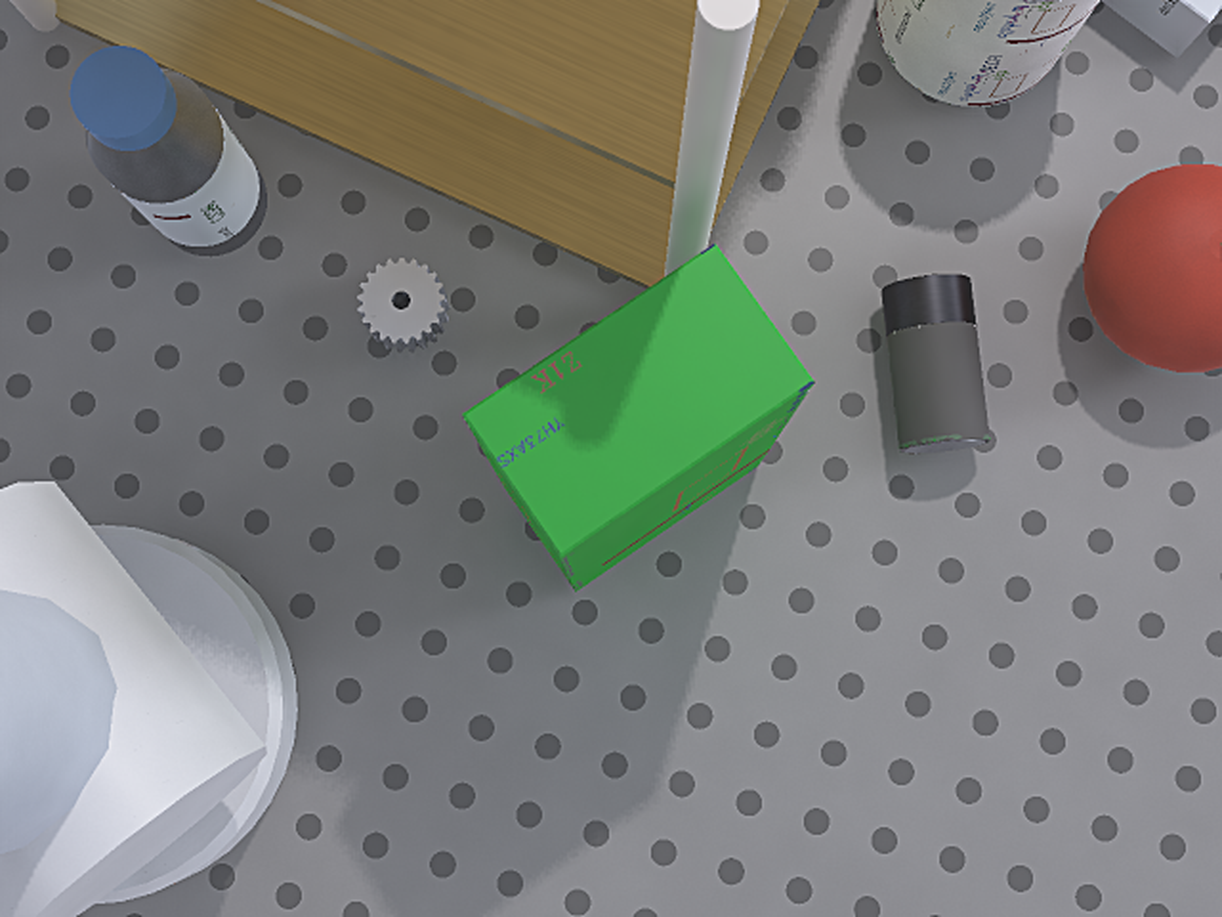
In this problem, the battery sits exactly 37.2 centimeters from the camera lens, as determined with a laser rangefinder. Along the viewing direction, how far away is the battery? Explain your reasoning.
Depth = 37.2 cm (your figure)
There's nothing to calculate: the depth is 37.2 cm.
